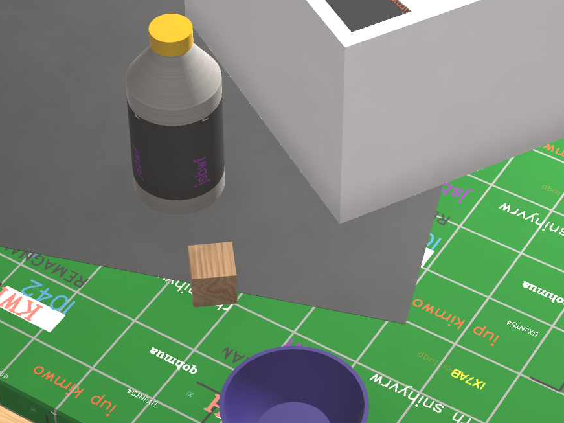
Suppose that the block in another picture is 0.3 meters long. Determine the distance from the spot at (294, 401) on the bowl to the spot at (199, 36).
about 0.38 meters
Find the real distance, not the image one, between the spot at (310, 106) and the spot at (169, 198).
about 0.12 meters
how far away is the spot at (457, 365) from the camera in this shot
about 1.27 meters
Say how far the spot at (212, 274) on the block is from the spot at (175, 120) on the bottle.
about 0.11 meters
